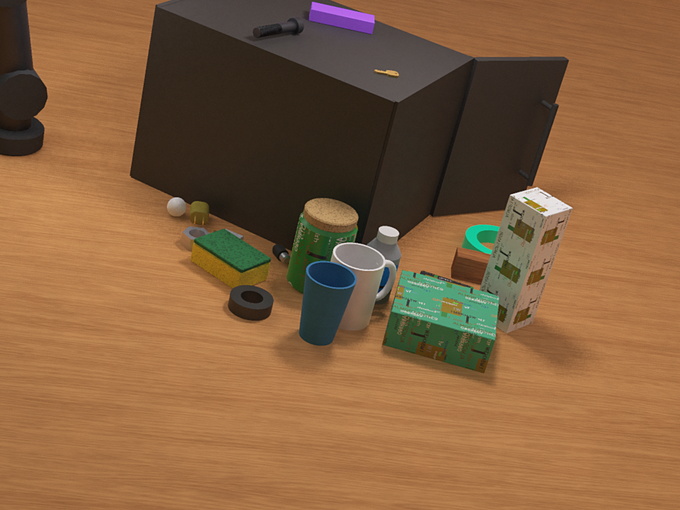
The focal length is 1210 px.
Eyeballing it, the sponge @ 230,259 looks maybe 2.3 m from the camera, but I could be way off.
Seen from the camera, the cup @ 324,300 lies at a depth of 1.6 m.
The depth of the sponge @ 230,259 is 1.71 m.
